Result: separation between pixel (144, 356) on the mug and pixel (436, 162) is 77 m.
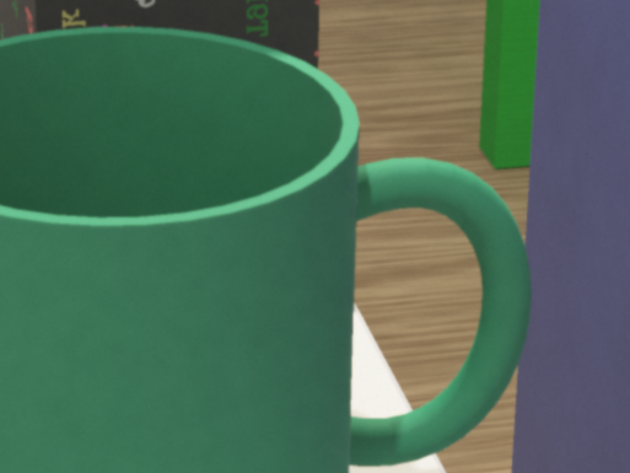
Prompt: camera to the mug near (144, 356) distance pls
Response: ~473 mm

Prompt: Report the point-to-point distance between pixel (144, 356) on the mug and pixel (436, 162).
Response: 77 m can't be right. It looks like about 77 mm.

